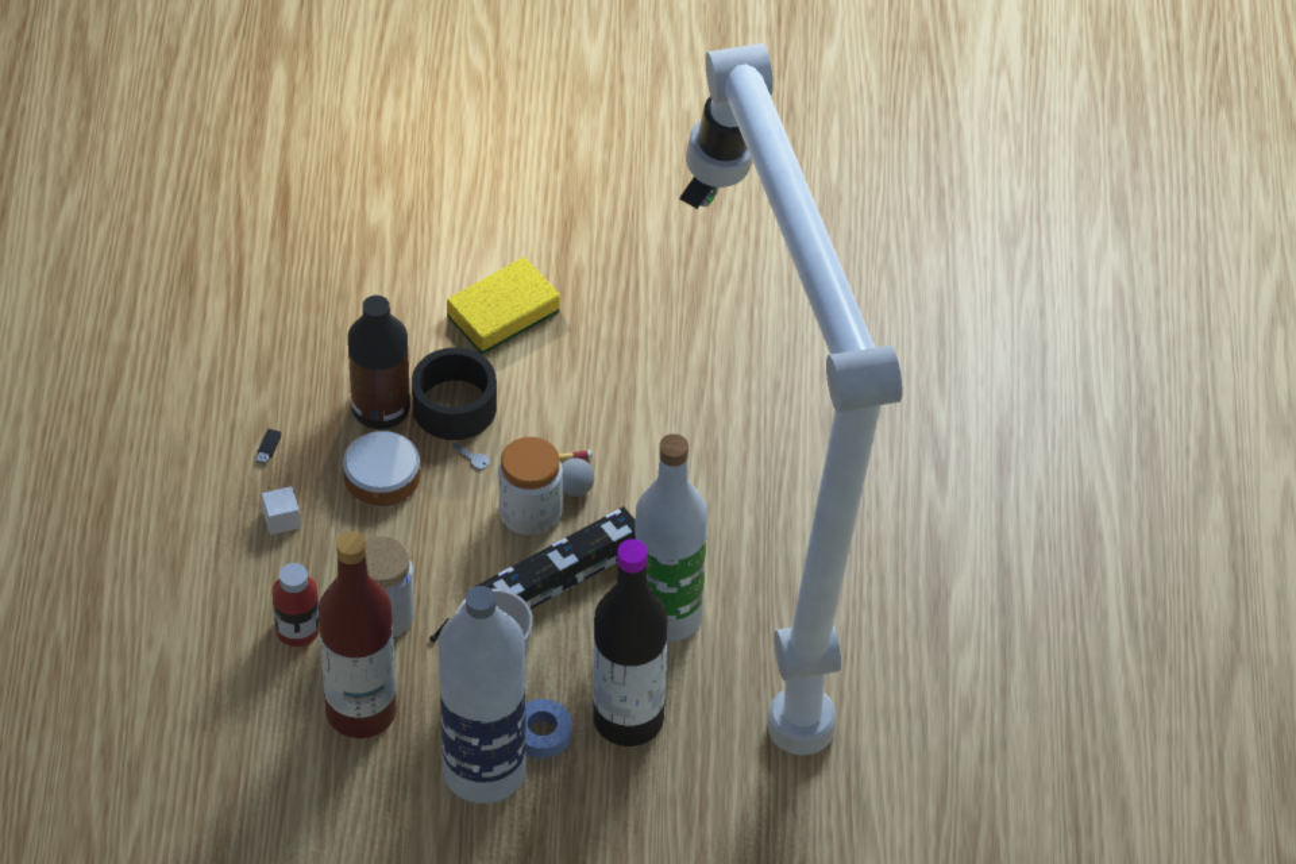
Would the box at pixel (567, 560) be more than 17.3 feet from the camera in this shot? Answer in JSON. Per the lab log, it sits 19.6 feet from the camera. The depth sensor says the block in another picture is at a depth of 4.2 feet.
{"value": true}
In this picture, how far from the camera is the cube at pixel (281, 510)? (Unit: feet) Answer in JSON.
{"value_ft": 19.8}
